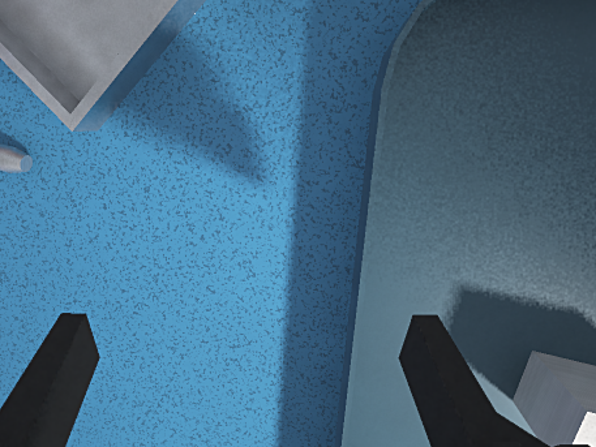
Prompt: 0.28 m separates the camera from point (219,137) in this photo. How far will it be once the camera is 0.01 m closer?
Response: 0.27 m.

